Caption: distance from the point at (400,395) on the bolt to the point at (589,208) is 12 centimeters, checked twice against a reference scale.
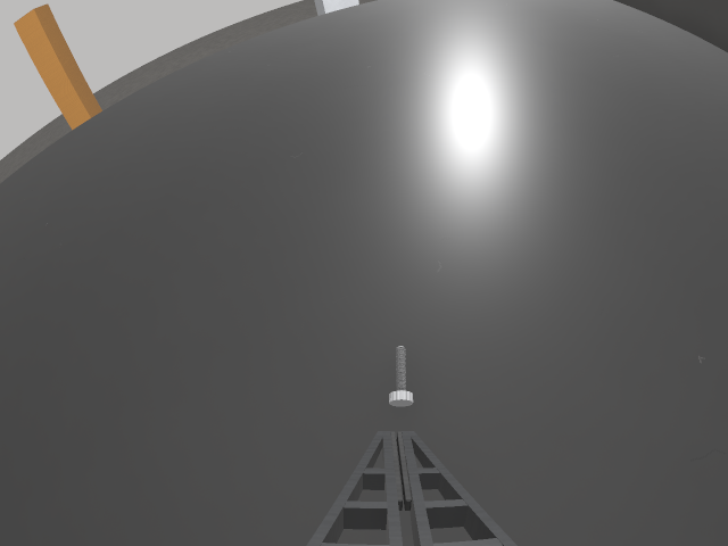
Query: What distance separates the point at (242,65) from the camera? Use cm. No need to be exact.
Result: approx. 34 centimeters
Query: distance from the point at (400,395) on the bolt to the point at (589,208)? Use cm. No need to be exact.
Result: 12 centimeters
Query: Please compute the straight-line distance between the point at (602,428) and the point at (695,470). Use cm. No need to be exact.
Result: approx. 4 centimeters
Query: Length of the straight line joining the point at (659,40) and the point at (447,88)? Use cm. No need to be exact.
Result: approx. 29 centimeters
